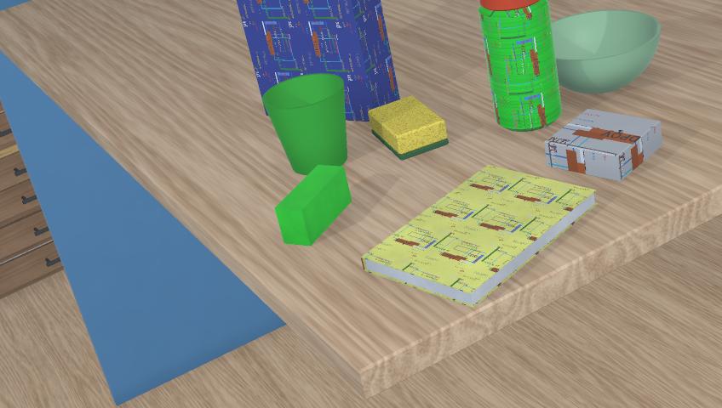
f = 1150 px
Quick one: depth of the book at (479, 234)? Approximately 1.016 m
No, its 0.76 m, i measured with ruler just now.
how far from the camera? 0.76 m
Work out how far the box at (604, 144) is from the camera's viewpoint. Approximately 0.815 m
